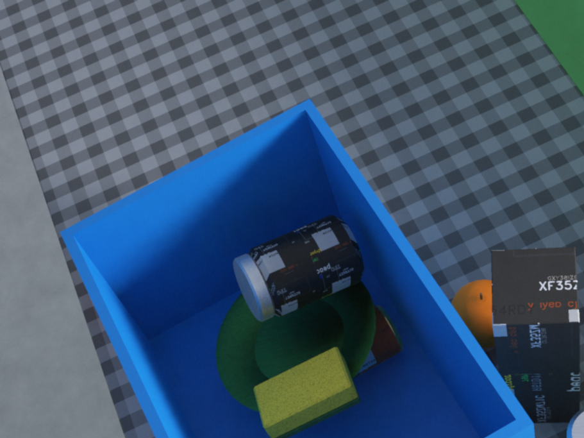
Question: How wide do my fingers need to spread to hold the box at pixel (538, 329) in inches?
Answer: About 2.7 inches

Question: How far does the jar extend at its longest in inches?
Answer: About 4.6 inches

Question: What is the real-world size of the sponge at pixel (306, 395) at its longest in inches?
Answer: About 3.5 inches

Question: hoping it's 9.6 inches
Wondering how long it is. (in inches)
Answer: About 3.5 inches

